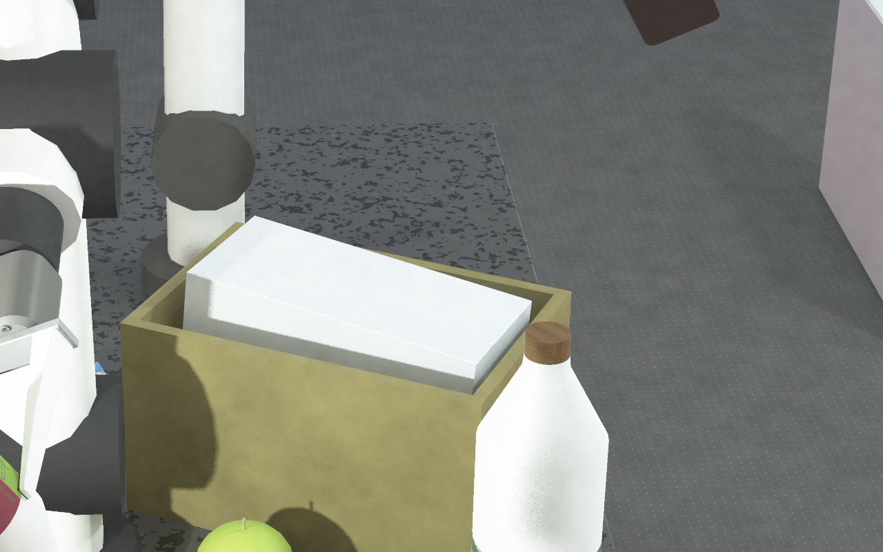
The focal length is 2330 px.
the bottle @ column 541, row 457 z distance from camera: 1.51 metres.
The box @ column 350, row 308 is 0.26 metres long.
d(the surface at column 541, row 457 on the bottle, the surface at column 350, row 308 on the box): 0.33 metres.
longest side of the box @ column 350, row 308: 0.26 metres.
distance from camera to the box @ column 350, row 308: 1.81 metres.
